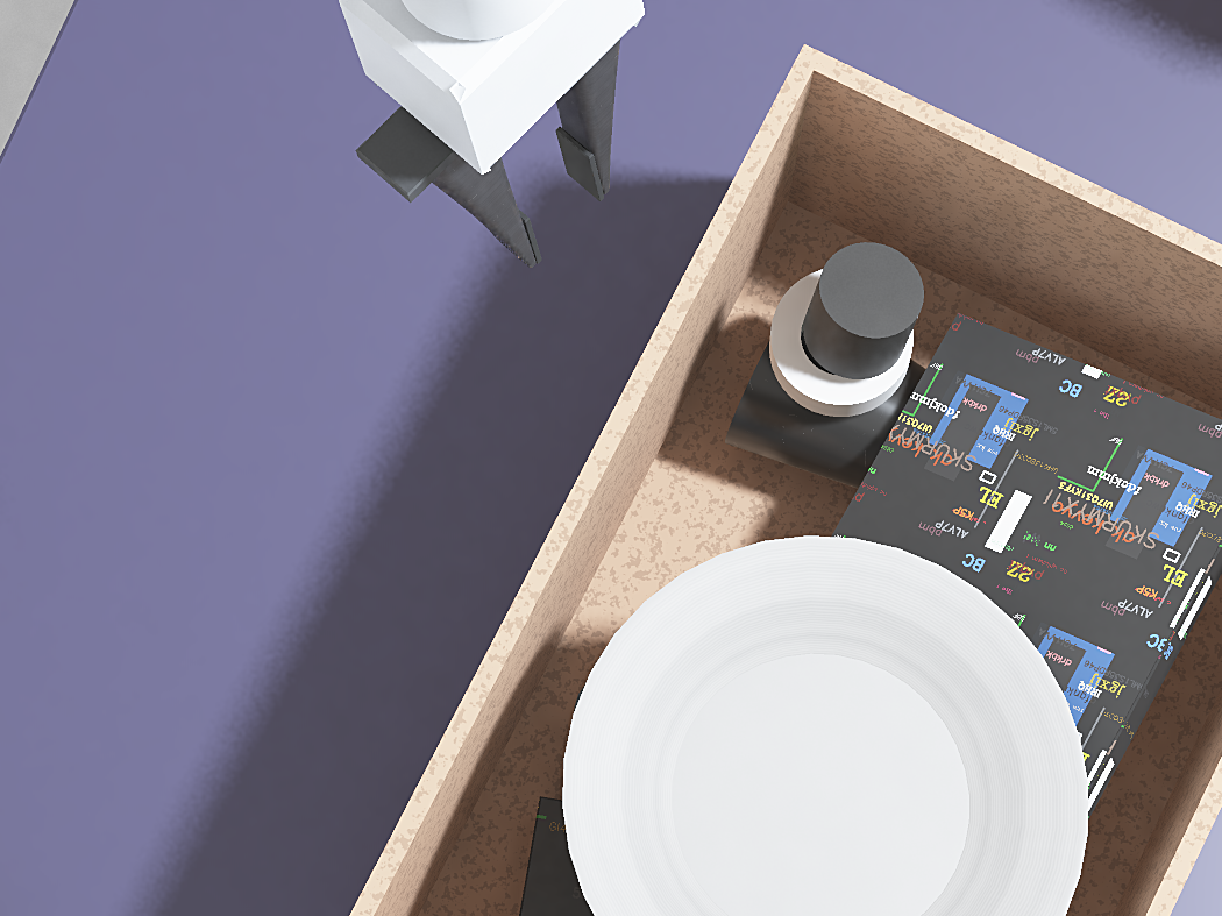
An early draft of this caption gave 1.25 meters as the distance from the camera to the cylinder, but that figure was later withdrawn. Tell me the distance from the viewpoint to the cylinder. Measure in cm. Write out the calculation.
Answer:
Physical size: about 3.9 cm
Edges: (814, 292), (912, 329)
Size in pixels = sqrt((912 - 814)^2 + (329 - 292)^2) = 105 px
Focal length: about 4200 px
Depth = focal length * physical size / size in pixels = 4200 * 3.9 / 105 = 156.0 cm
